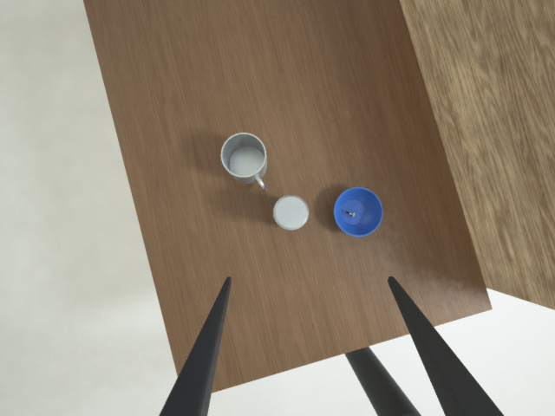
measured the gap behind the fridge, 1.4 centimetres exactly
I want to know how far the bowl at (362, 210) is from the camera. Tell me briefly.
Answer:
The distance between the lens and the bowl at (362, 210) is 55.4 centimetres.
